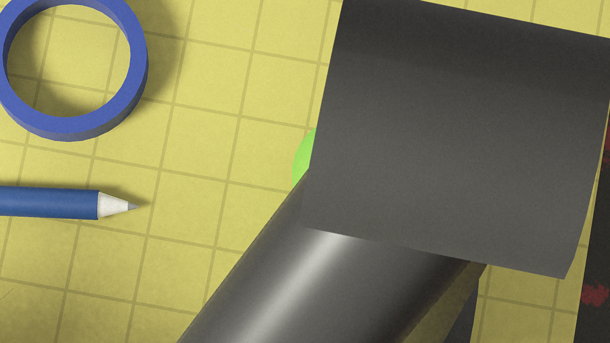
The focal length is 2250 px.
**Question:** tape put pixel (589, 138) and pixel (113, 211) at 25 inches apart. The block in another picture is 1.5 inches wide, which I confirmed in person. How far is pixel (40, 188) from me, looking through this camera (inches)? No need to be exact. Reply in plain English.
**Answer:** It's 53 inches away.

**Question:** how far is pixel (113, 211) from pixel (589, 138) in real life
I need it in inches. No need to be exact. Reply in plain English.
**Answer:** That's given as 25 inches.

